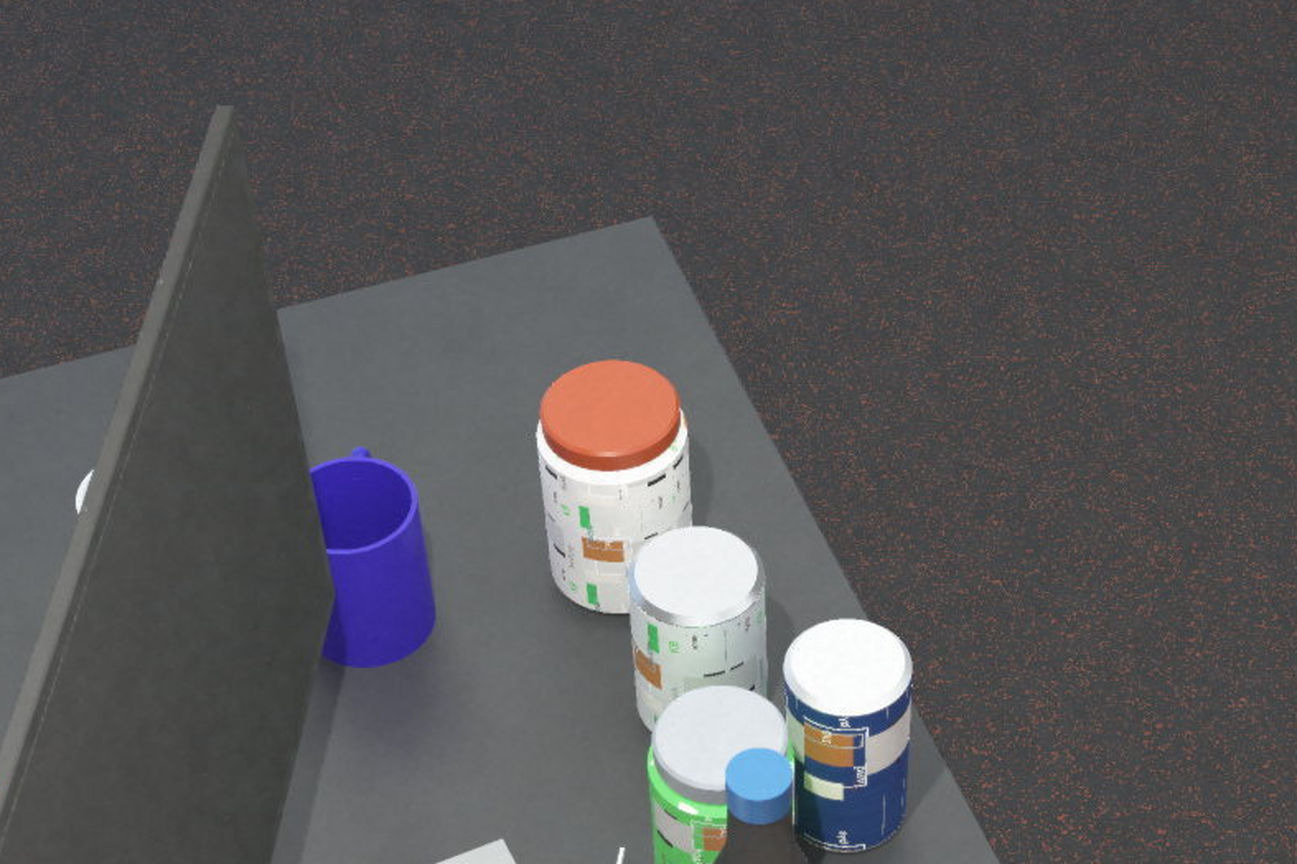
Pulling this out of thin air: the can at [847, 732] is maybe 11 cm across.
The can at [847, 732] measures 6 cm across.
